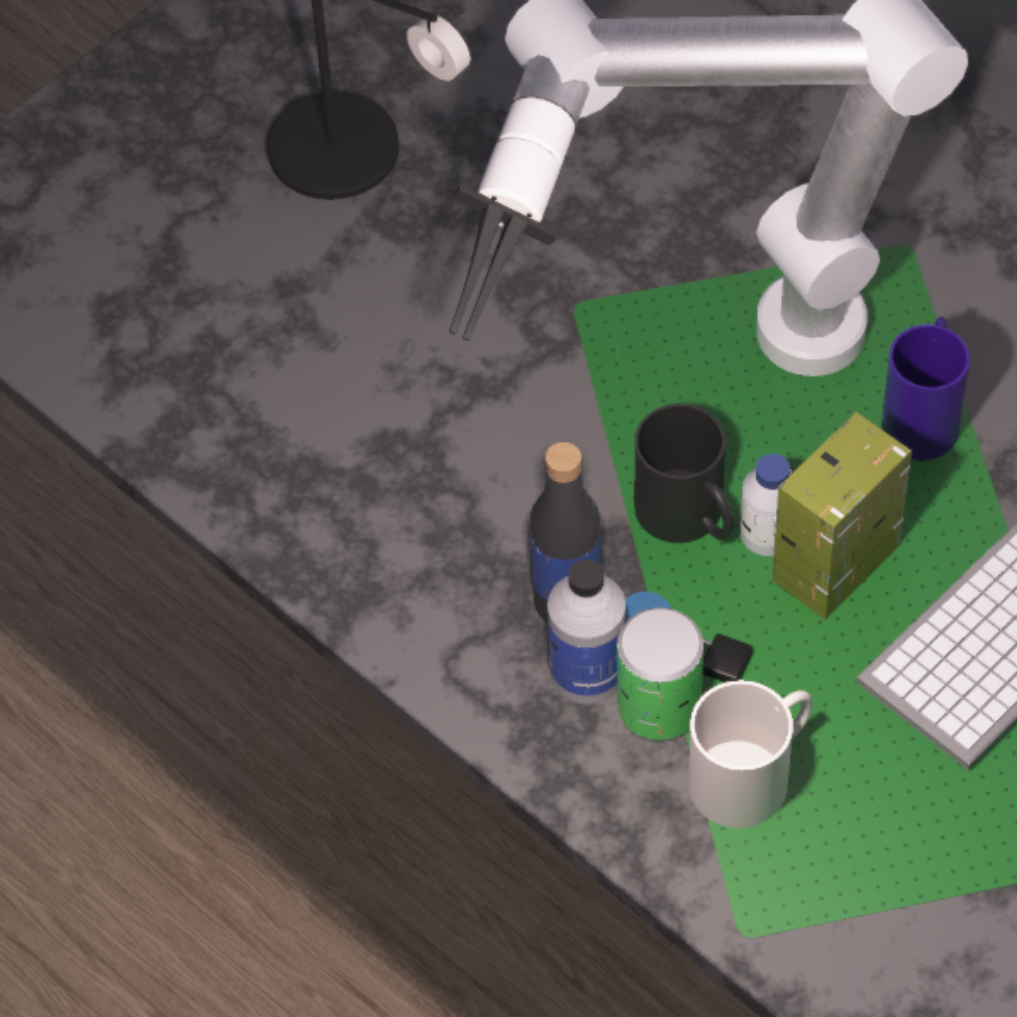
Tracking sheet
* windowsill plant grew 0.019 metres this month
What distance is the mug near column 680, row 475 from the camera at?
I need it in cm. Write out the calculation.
Actual span ~ 12.6 cm
Opposite edges: (675, 404), (686, 540)
Apparent span = sqrt((686 - 675)**2 + (540 - 404)**2) = 136 px
Focal length ~ 3390 px
Depth = focal length * actual span / apparent span = 3390 * 12.6 / 136 = 314.1 cm
